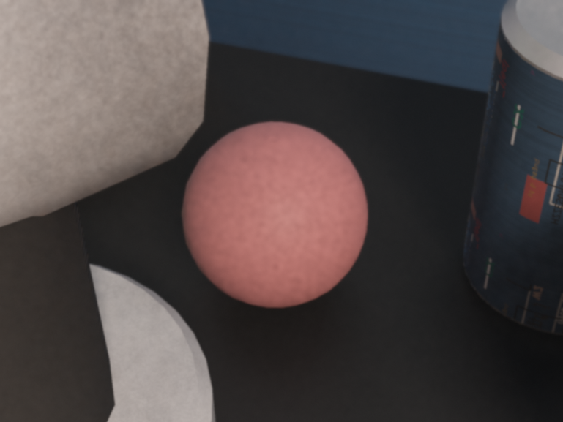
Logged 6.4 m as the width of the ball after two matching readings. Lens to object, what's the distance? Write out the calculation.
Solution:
6.4 m can't be right, so I'll go by the picture.
Physical span ≈ 6.4 cm
Opposite edges: (209, 279), (340, 149)
Span in the image = √((340 − 209)² + (279 − 149)²) = 185 px
Focal length ≈ 970 px
Distance = focal length × physical span ÷ span in the image = 970 × 6.4 ÷ 185 = 33.6 cm
